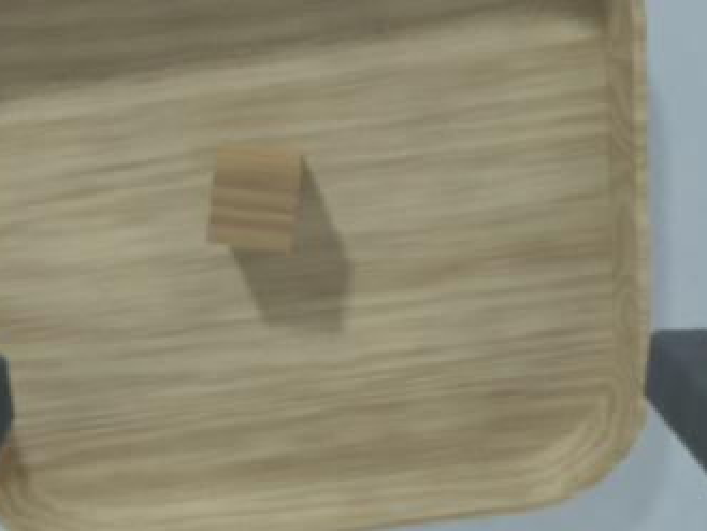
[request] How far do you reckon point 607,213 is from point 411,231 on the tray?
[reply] 5.8 cm
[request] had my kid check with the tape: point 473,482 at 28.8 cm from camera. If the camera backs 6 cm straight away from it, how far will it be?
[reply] 34.8 cm
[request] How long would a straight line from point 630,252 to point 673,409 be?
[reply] 14.6 cm
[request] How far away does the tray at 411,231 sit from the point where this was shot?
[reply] 26.1 cm
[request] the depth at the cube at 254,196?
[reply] 23 cm
